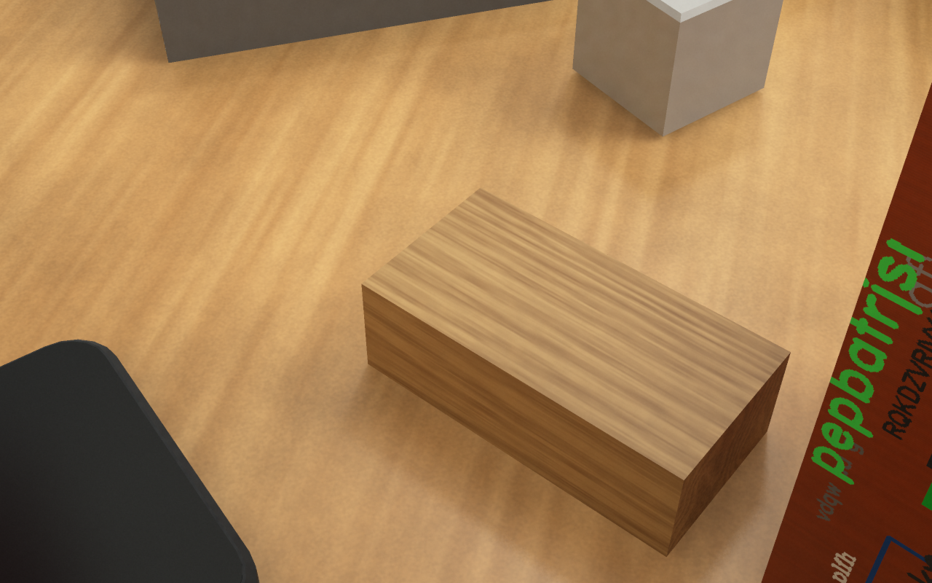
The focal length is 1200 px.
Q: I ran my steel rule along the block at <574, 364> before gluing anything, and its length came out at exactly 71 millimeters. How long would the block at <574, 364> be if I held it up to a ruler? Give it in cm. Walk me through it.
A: True size = 7.1 cm (given)
There's nothing to calculate: the length is 7.1 cm.
